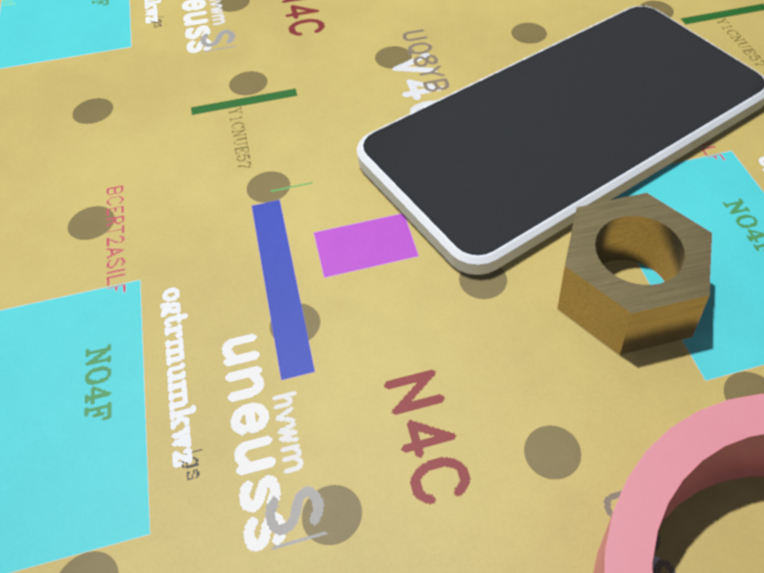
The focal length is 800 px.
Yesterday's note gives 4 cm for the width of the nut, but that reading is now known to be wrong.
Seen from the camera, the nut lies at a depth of 23.7 cm.
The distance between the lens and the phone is 27.1 cm.
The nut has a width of 3.8 cm.
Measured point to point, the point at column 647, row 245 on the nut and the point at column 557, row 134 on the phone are 5.4 cm apart.
